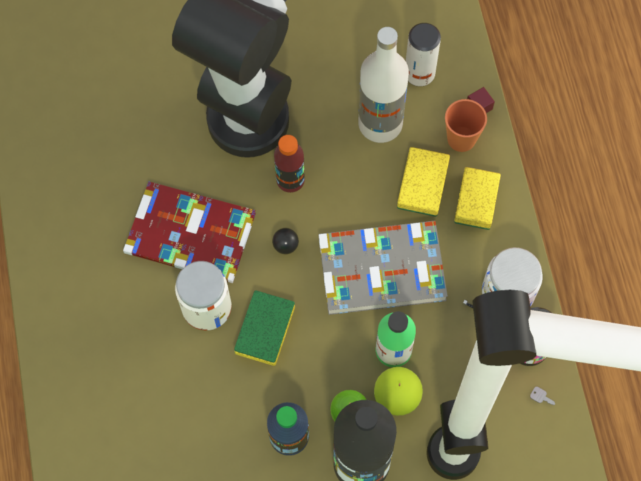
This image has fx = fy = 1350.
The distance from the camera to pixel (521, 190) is 2.27 m.
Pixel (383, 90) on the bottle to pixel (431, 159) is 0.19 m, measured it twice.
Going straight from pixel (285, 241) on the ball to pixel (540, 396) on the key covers 0.47 m.
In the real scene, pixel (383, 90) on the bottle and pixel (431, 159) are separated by 0.19 m, point to point.
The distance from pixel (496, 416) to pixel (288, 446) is 0.34 m.
